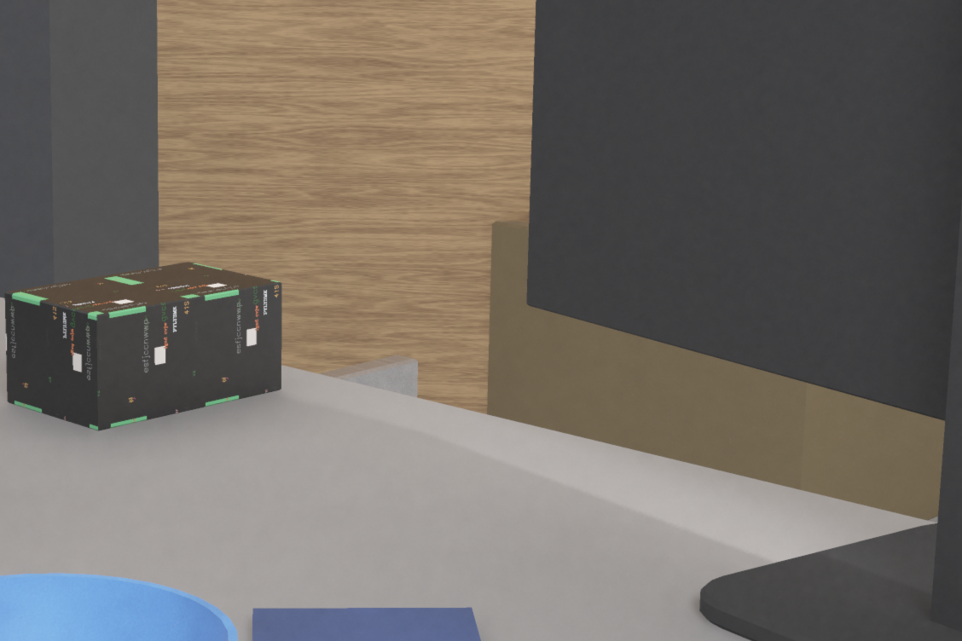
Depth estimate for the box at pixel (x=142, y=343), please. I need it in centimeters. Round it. About 112 cm from the camera.
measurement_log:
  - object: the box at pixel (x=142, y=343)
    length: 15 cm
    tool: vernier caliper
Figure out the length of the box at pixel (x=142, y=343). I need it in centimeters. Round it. 15 cm.
